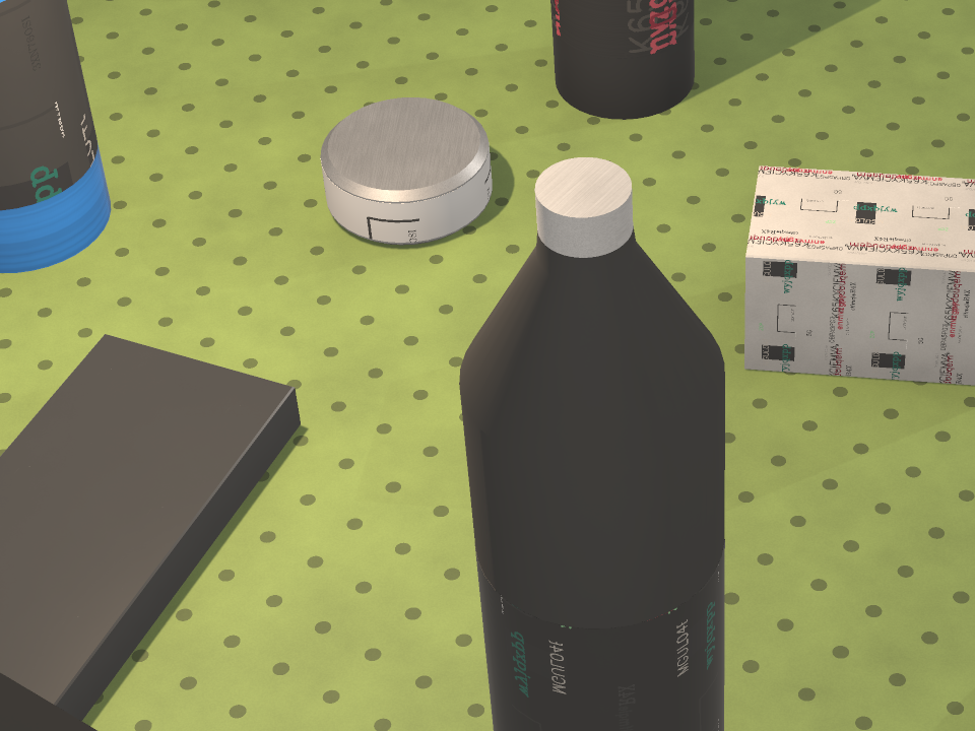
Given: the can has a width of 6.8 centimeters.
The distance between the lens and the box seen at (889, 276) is 88 centimeters.
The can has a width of 6.8 centimeters.
